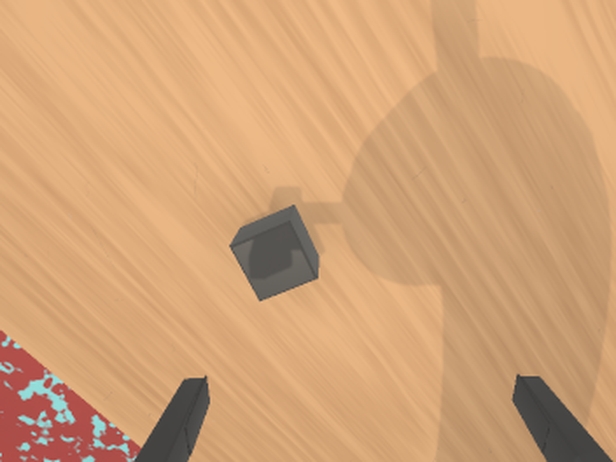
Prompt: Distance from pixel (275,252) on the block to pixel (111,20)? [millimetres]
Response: 118 mm.

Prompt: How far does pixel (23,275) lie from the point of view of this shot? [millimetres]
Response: 256 mm.

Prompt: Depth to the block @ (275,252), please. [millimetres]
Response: 213 mm.

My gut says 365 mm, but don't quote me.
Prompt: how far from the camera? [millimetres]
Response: 213 mm.

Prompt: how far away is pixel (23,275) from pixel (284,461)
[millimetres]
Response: 182 mm.

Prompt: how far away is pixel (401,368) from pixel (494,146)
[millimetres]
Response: 128 mm.

